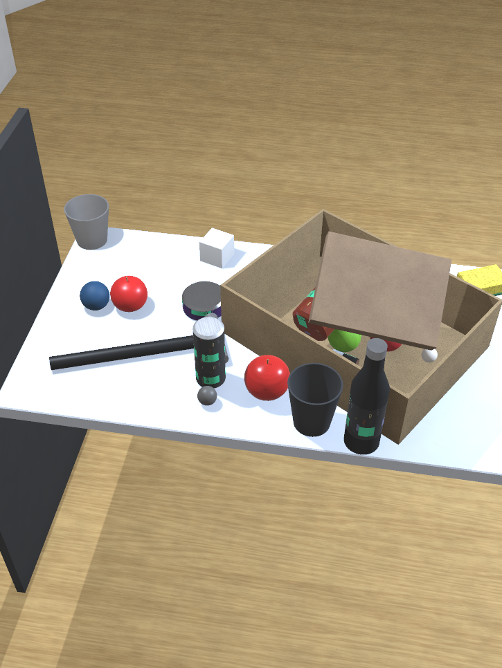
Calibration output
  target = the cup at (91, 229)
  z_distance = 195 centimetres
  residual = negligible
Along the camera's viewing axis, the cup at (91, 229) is 195 centimetres out.
